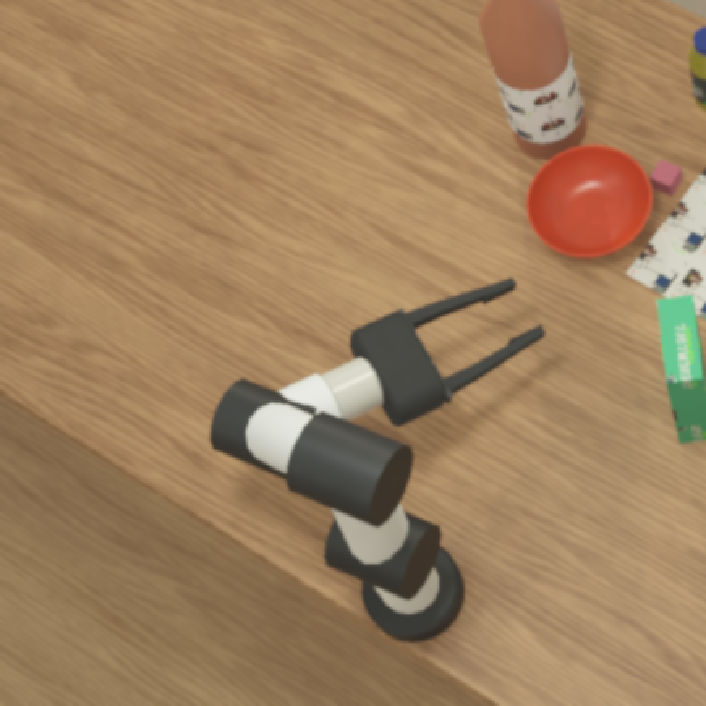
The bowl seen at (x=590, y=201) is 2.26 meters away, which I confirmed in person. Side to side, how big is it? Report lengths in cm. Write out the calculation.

Distance from the camera ≈ 226.0 cm (as stated)
Opposite edges: (527, 202), (651, 202)
Apparent size = 651 - 527 = 124 px
Focal length ≈ 2000 px
Real size = distance from the camera × apparent size / focal length = 226.0 × 124 / 2000 = 14.0 cm
